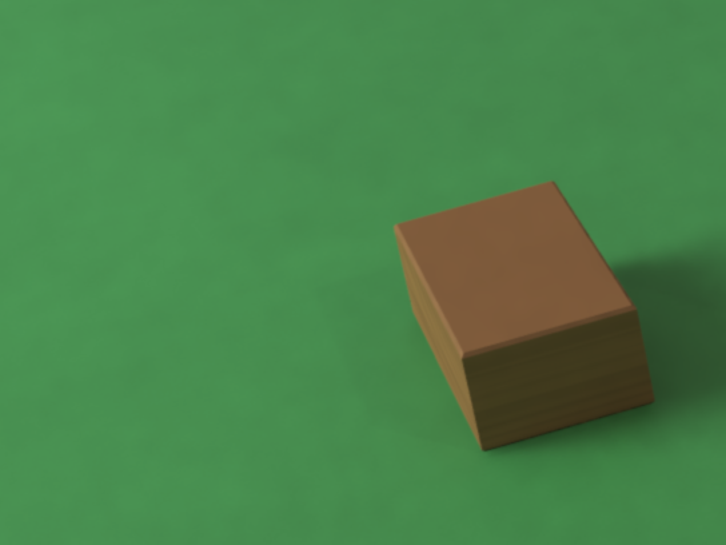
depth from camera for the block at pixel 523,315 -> 0.69 m
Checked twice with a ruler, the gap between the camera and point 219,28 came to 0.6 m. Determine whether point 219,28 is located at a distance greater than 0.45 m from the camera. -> Yes
